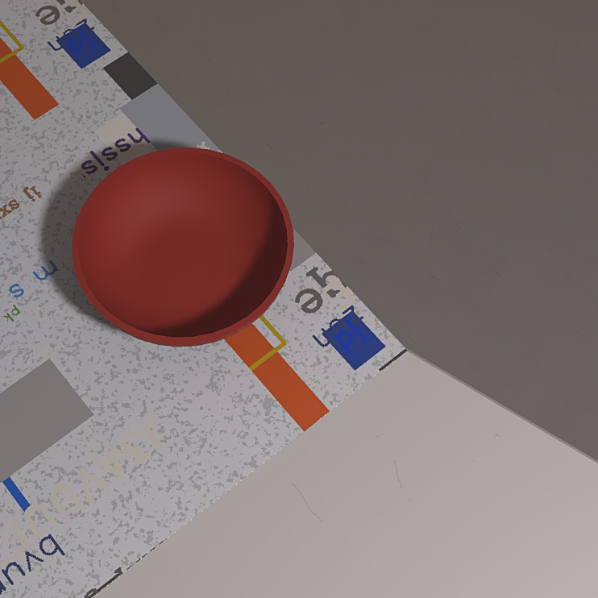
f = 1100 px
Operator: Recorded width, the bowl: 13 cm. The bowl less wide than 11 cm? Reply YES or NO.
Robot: NO
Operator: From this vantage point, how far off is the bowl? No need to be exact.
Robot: The camera is 68 cm from the bowl.
